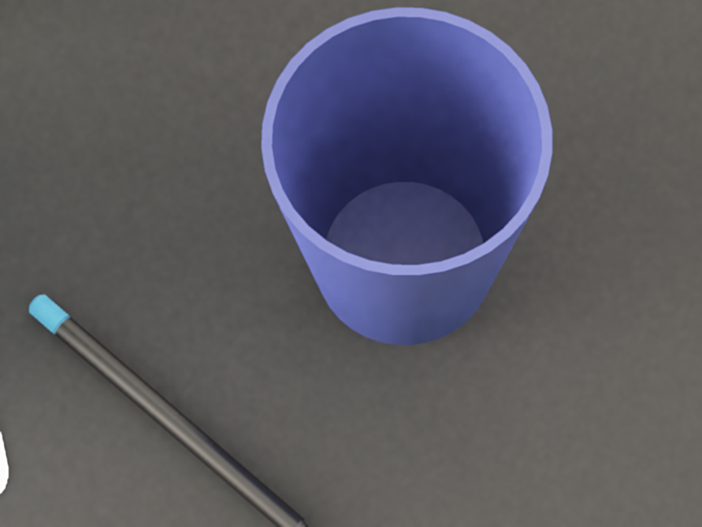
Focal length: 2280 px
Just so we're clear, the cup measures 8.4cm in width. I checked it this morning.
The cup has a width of 8.4cm.
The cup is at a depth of 75.7cm.
